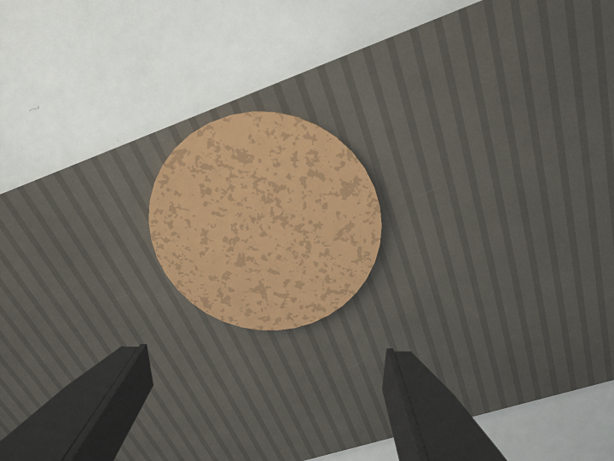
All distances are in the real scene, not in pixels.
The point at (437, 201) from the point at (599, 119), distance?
71 millimeters

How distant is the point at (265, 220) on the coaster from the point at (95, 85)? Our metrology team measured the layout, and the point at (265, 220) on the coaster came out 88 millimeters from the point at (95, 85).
88 millimeters

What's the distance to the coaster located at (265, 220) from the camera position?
166 millimeters

